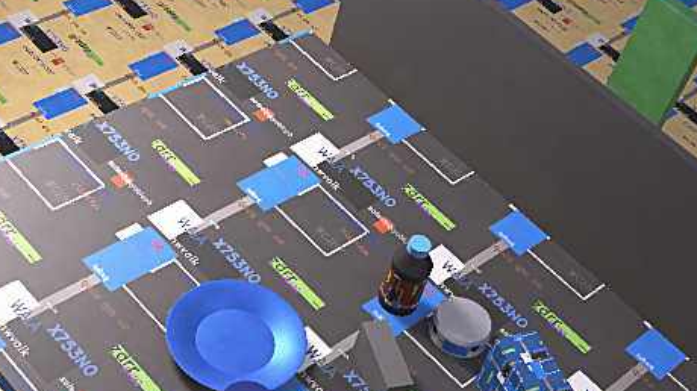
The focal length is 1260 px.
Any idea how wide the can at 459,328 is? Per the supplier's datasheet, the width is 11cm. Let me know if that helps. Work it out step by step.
Real span = 11.0 cm (from the question)
Answer: 11.0 cm
